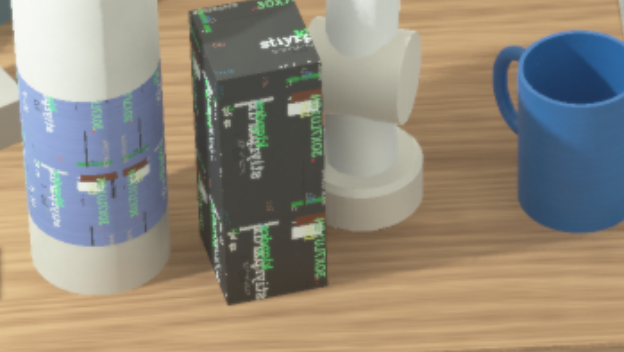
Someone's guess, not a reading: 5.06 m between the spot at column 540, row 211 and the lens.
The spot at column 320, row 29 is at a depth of 3.01 m.
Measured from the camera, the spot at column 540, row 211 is 3.06 m away.
